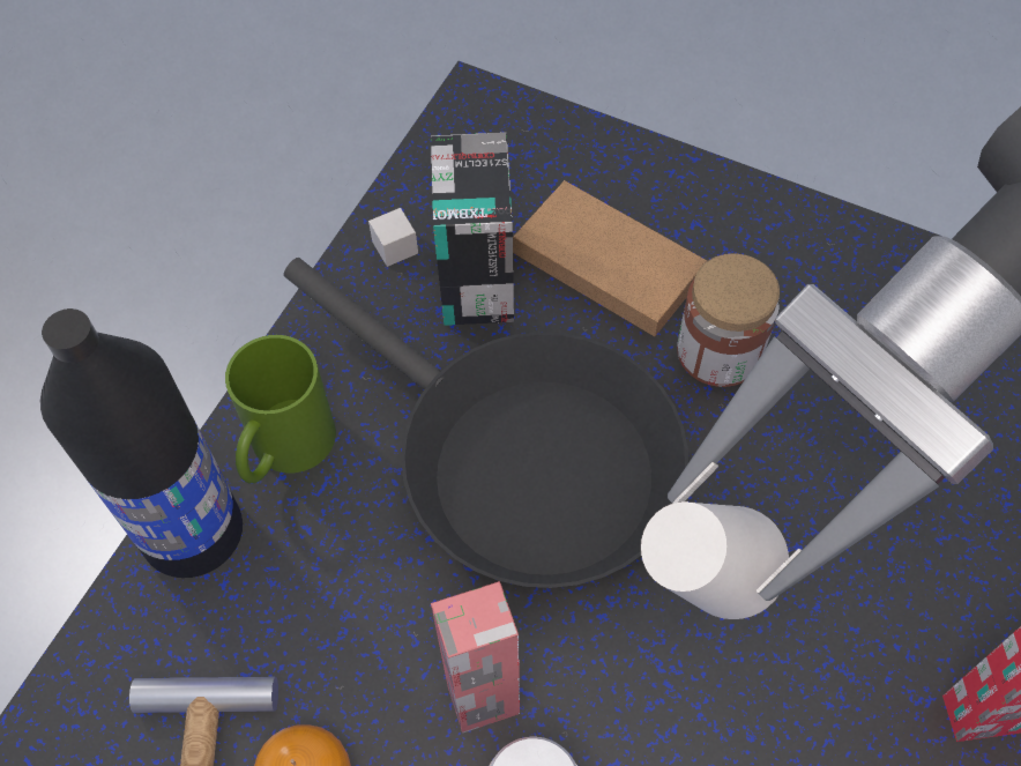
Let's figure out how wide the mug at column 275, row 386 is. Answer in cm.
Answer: 7 cm.
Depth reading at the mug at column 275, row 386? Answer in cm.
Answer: 104 cm.
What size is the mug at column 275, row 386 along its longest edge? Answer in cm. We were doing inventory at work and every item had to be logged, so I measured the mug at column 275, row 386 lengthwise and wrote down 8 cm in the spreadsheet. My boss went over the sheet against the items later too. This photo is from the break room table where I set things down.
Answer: 8 cm.
